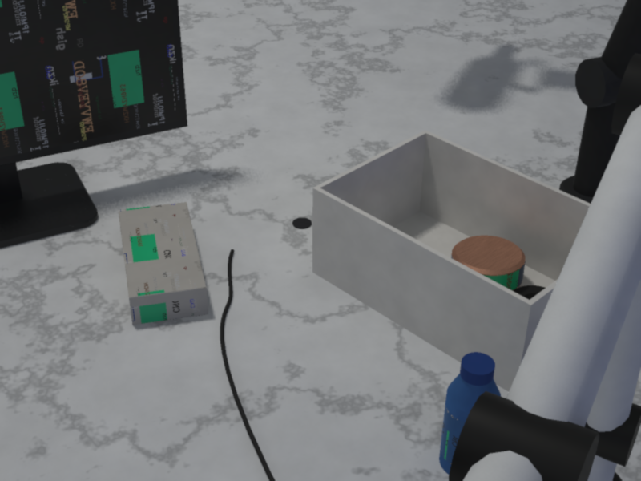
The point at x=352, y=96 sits 156.8cm from the camera.
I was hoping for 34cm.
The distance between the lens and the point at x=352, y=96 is 156.8cm.
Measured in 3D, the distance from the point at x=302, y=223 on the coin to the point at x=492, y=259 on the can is 26.9cm.
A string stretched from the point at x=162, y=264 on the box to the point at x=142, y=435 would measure 23.5cm.
